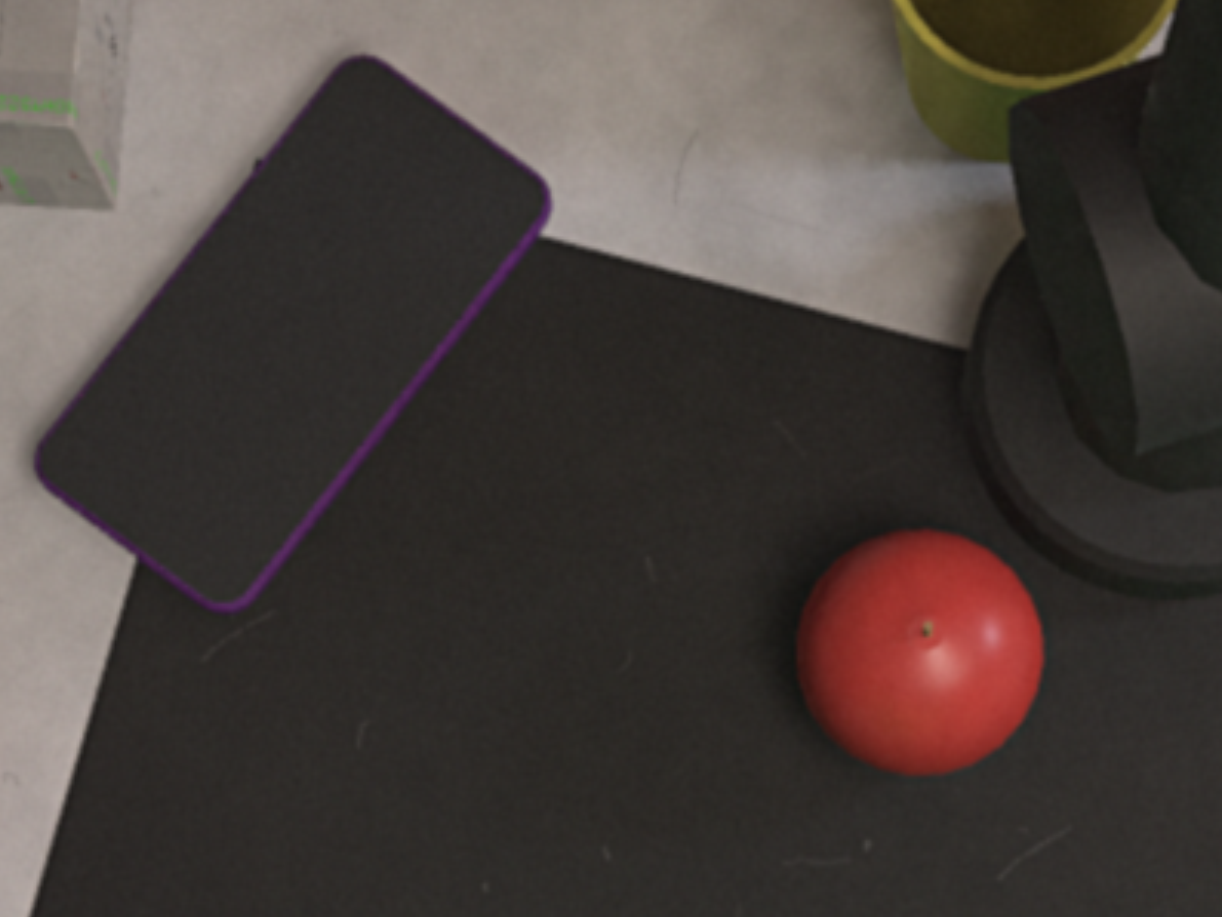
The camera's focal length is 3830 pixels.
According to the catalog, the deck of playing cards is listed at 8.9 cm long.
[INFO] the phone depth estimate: 110.2 cm.
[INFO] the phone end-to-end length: 15.9 cm.
